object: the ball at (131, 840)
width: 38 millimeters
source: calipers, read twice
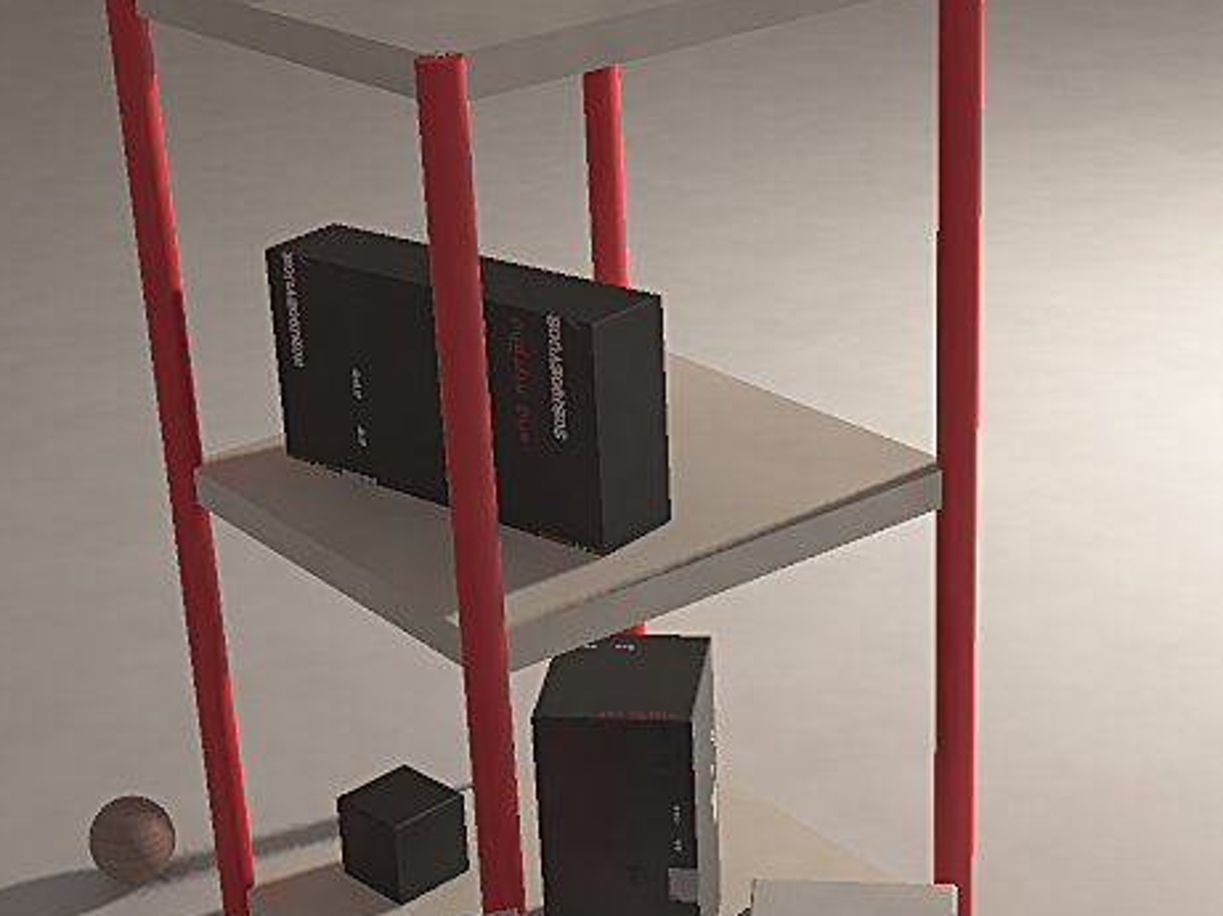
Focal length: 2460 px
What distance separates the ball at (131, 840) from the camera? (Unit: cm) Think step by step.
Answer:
Real size ~ 3.8 cm (your figure)
Endpoints: (88, 840), (173, 840)
Apparent size = 173 - 88 = 85 px
Distance = focal length * real size / apparent size = 2460 * 3.8 / 85 = 110.0 cm
